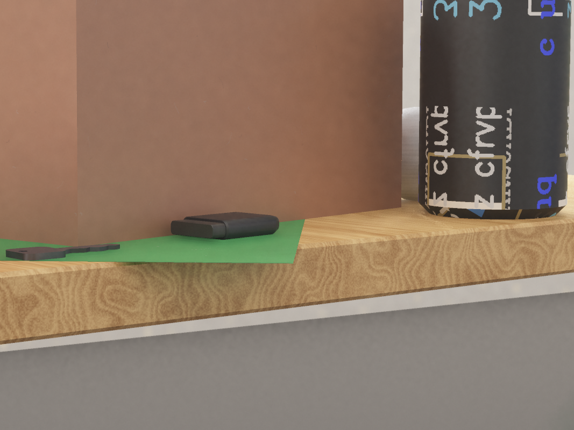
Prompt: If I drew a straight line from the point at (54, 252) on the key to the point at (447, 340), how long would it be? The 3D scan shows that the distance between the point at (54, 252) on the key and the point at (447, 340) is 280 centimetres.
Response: 280 centimetres

